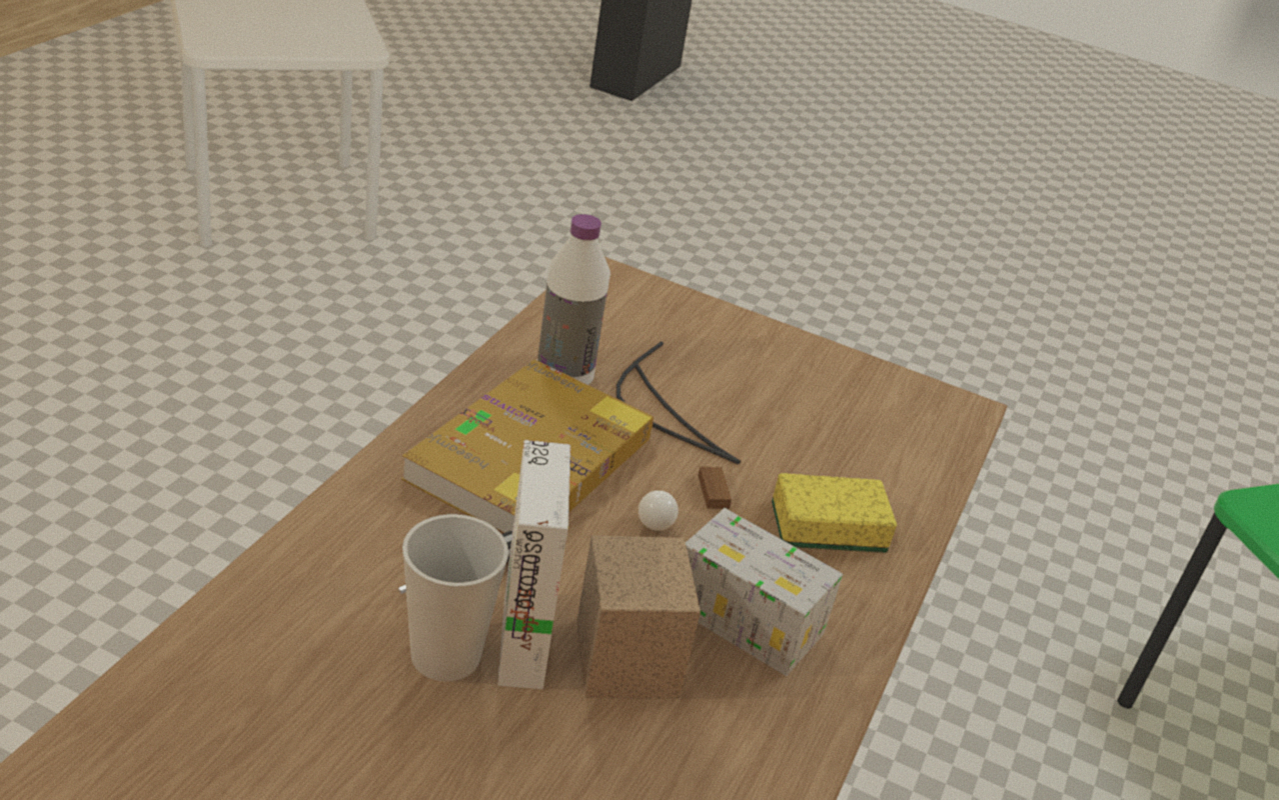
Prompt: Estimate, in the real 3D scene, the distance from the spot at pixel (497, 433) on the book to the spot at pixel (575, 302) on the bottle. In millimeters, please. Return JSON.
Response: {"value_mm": 160}

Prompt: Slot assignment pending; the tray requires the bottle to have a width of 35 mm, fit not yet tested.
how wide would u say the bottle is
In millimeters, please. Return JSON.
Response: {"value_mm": 60}

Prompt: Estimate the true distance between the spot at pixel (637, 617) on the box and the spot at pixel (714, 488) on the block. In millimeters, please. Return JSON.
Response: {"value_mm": 287}

